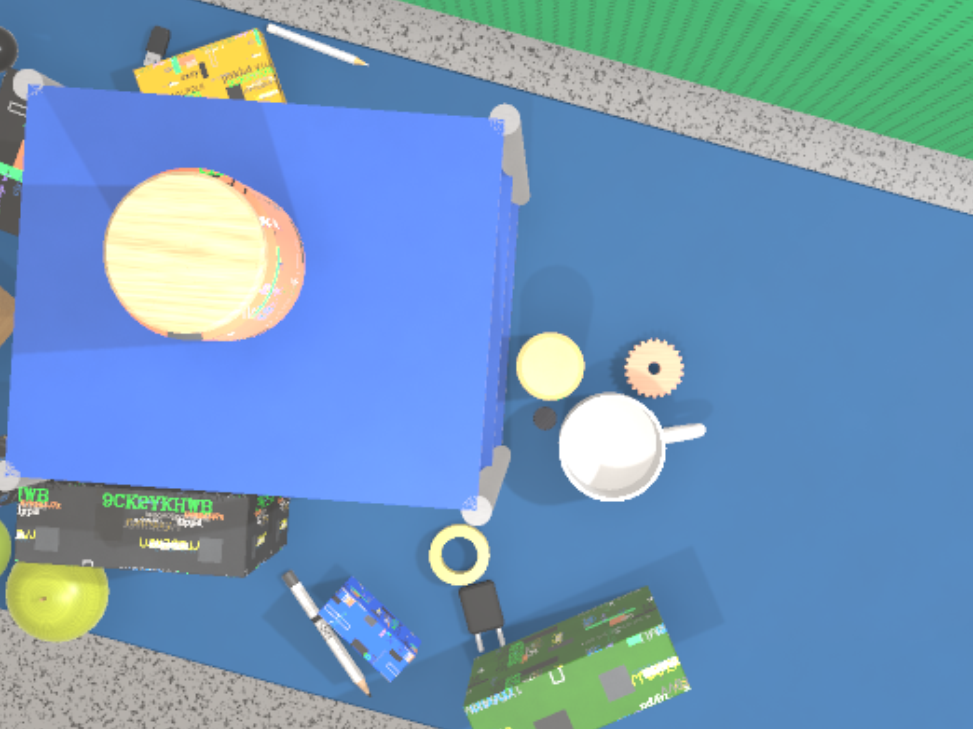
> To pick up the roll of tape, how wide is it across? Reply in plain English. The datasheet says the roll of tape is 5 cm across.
The width of the roll of tape is 5 cm.
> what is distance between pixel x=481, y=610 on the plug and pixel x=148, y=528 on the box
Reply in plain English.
The segment joining pixel x=481, y=610 on the plug and pixel x=148, y=528 on the box has a length of 32 cm.
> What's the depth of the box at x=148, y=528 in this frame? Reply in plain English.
The range from the camera to the box at x=148, y=528 is 132 cm.
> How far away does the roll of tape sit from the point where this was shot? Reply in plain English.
The roll of tape sits 152 cm from the camera.
